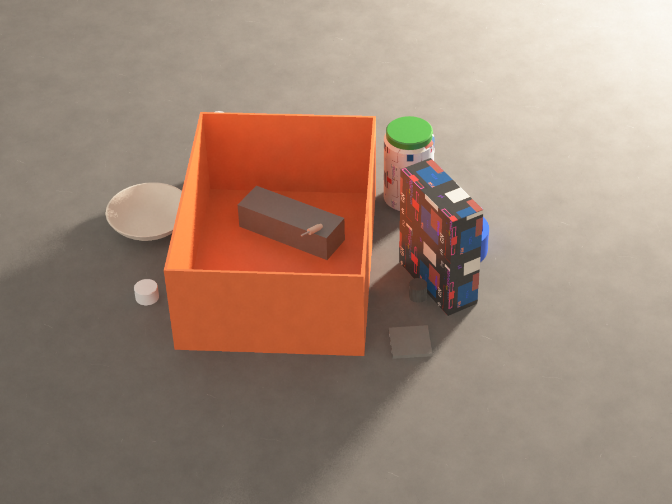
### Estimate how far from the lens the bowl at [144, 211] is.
2.48 m

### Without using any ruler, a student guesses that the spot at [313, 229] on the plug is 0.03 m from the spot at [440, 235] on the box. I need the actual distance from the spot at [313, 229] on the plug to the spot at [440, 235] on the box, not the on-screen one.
0.25 m

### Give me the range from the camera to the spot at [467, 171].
2.55 m

